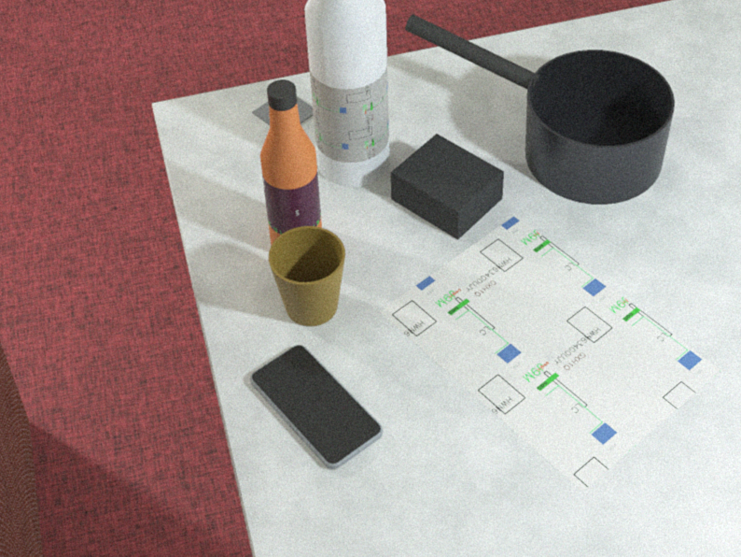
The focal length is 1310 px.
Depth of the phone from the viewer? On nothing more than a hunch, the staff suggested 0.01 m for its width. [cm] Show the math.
Actual size ≈ 6.9 cm
Opposite edges: (291, 428), (340, 383)
Apparent size = √((340 - 291)² + (428 - 383)²) = 67 px
Depth = focal length · actual size / apparent size = 1310 · 6.9 / 67 = 134.9 cm
